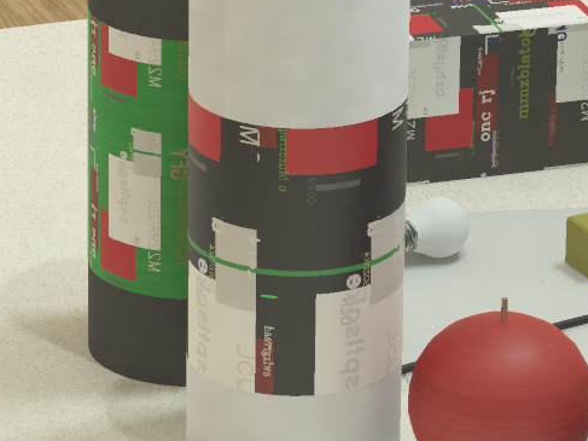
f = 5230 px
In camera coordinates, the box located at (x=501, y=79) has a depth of 2.4 m.
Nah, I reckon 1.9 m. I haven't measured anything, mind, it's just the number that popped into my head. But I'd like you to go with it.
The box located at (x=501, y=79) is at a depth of 2.4 m.
